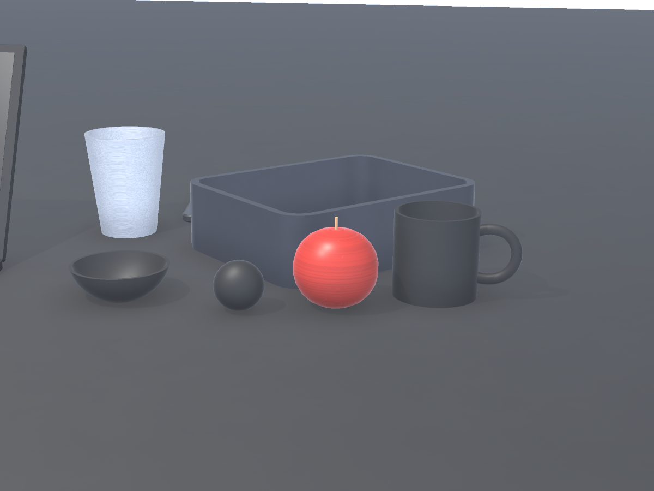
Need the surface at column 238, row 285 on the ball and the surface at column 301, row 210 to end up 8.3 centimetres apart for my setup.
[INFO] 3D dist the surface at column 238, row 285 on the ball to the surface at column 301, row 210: 30.2 centimetres.
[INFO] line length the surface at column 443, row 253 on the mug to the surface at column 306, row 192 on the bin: 29.9 centimetres.
